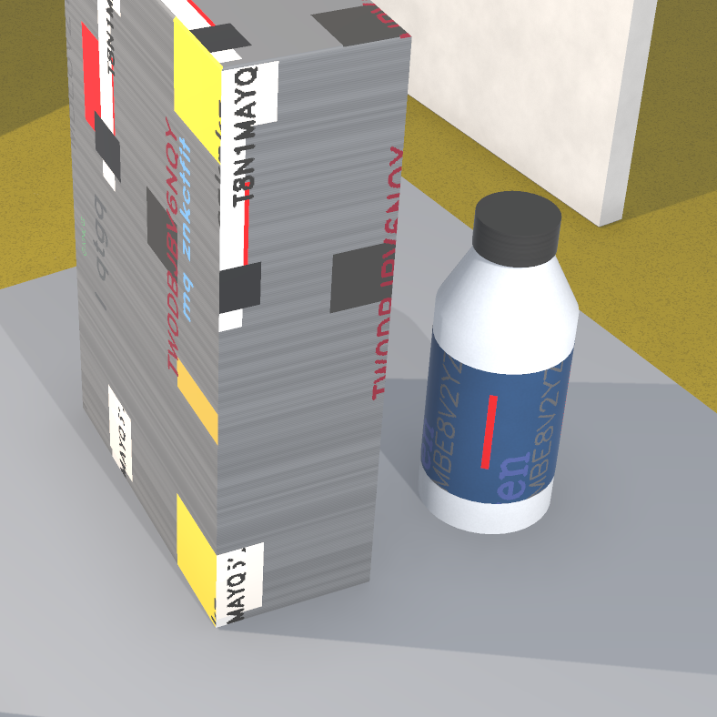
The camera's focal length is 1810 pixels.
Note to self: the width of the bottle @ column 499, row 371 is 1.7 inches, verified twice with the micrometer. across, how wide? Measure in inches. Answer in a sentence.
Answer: The answer is 1.7 inches.
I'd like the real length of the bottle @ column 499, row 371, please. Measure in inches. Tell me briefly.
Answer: 4.4 inches.
